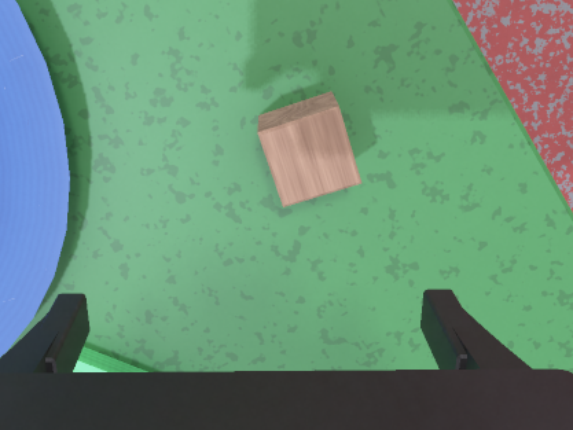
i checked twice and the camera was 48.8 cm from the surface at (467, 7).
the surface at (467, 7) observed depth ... 48.8 cm
